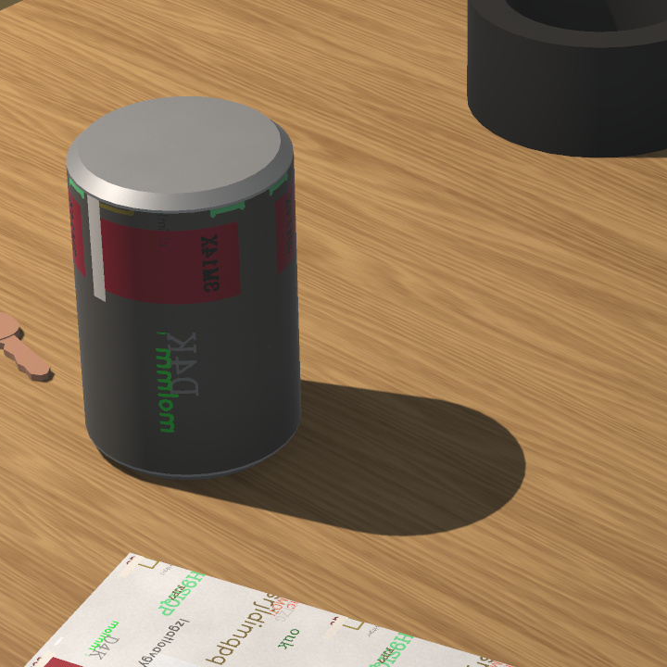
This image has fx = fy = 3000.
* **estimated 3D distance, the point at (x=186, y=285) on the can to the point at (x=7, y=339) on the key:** 13.7 cm
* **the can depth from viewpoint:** 95.9 cm
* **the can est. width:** 7.3 cm
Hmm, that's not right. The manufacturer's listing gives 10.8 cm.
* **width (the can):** 10.8 cm
